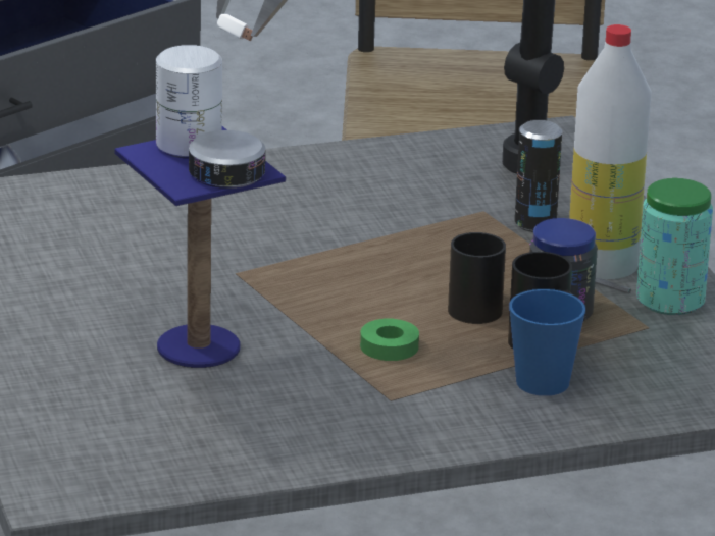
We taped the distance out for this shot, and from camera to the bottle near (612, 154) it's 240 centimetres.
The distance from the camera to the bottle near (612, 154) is 240 centimetres.
